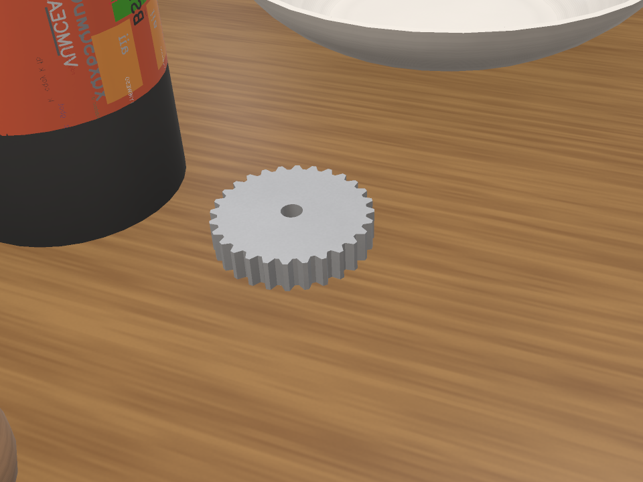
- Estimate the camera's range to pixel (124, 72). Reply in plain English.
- It's roughly 21.9 cm from the lens.
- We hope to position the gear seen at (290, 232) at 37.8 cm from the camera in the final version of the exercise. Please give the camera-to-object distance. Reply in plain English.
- Depth: 22.2 cm.
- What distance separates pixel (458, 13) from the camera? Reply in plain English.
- Roughly 35.6 cm.
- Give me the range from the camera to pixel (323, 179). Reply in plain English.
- The camera is 24.3 cm from pixel (323, 179).
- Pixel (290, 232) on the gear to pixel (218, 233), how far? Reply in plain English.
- They're about 2.1 cm apart.
